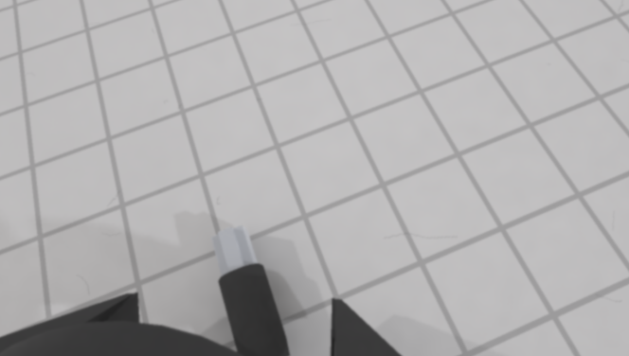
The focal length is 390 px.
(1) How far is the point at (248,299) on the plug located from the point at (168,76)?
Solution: ~11.1cm.
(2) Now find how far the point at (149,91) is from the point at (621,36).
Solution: ~21.1cm.
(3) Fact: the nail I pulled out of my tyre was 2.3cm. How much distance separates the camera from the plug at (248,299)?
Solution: ~12.8cm.
